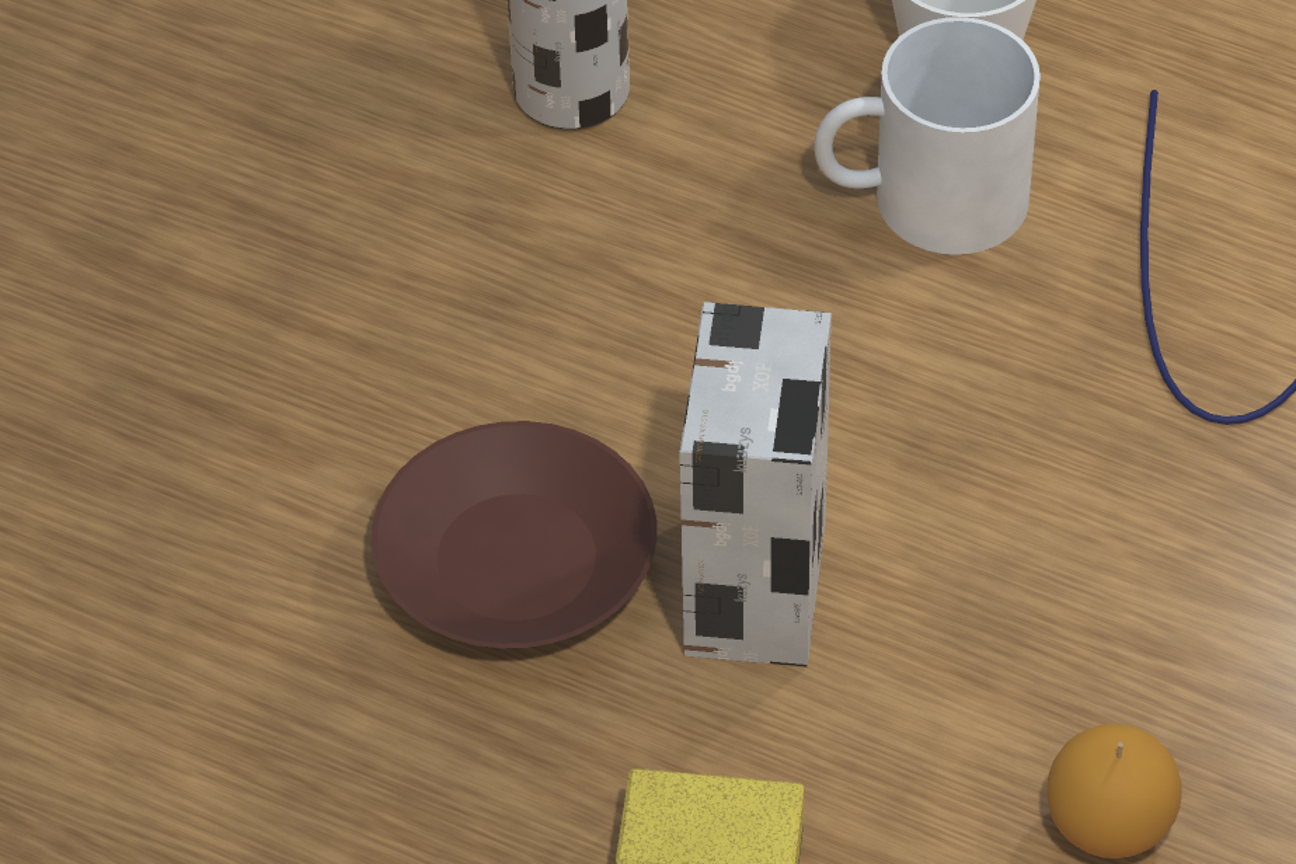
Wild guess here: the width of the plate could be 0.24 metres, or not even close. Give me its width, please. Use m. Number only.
0.14
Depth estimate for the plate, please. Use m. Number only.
1.99
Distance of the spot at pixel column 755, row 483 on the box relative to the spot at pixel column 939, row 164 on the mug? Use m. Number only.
0.3
